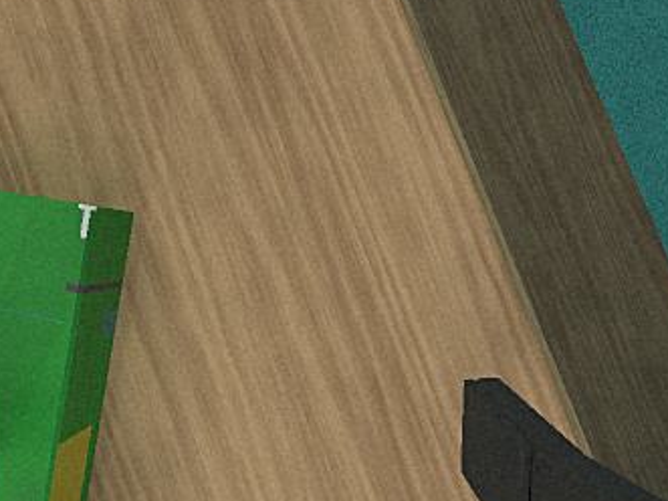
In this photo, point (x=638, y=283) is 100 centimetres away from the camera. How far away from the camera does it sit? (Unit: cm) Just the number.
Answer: 100
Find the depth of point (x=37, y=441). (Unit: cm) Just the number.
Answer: 13.5
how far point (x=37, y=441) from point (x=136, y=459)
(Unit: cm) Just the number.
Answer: 2.7
